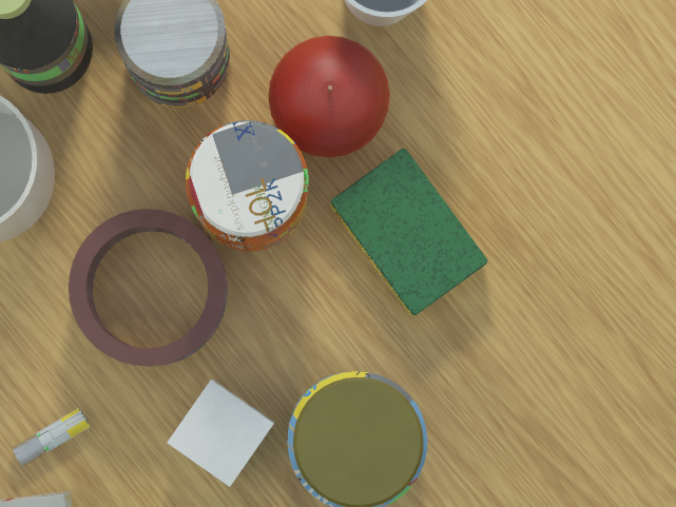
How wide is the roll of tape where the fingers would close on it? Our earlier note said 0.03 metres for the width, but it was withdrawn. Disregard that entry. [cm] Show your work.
Distance: about 141.9 cm
Edges: (92, 232), (204, 344)
Apparent span = sqrt((204 - 92)^2 + (344 - 232)^2) = 158 px
Focal length: about 2280 px
Actual span = distance * apparent span / focal length = 141.9 * 158 / 2280 = 9.8 cm
